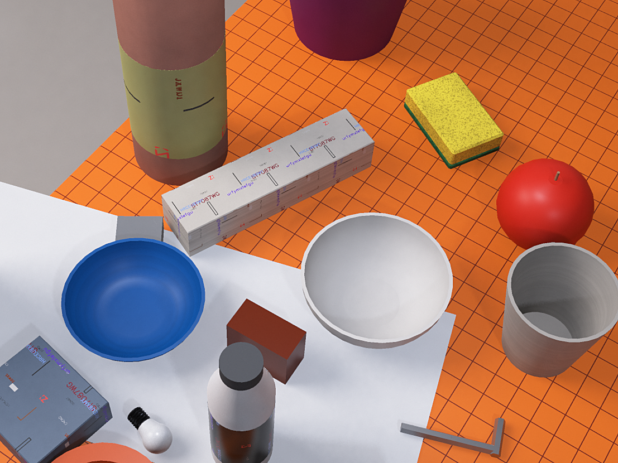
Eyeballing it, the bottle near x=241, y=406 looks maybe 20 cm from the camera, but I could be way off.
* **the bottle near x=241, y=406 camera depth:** 70.9 cm.
